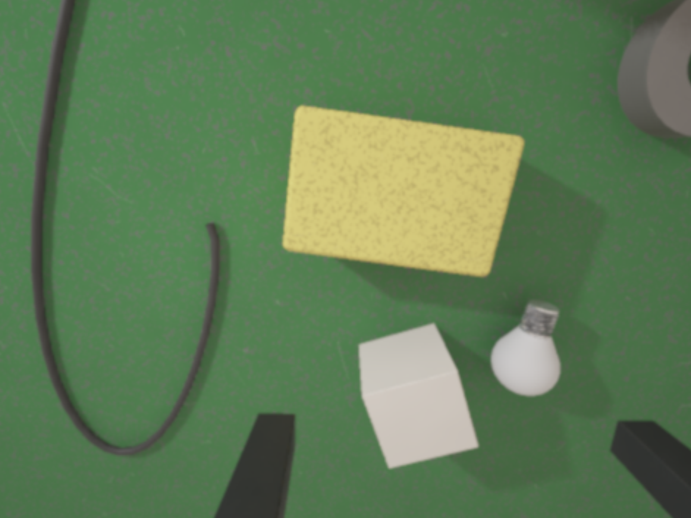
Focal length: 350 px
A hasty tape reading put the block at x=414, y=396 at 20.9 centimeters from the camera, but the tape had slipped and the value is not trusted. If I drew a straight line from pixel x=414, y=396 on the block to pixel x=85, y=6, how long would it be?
Taking depth into account, pixel x=414, y=396 on the block and pixel x=85, y=6 are 26.4 centimeters apart.
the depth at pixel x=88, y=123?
Measured from the camera, pixel x=88, y=123 is 19.3 centimeters away.
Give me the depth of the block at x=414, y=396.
The camera sees the block at x=414, y=396 at a depth of 18.7 centimeters.
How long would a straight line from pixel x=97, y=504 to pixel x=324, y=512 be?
Going straight from pixel x=97, y=504 to pixel x=324, y=512 covers 18 centimeters.
